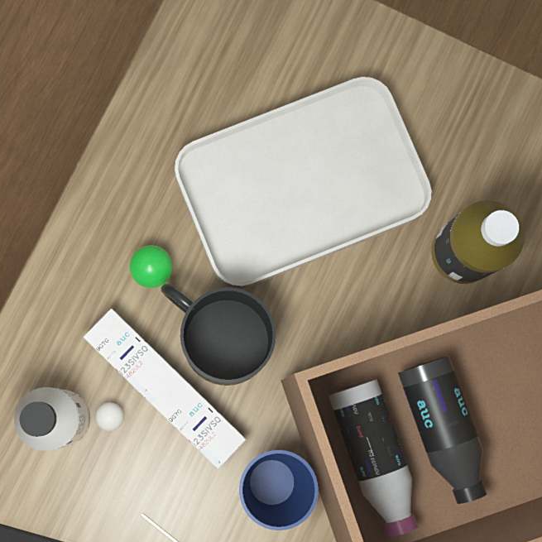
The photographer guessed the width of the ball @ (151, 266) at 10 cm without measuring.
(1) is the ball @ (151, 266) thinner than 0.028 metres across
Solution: Nope
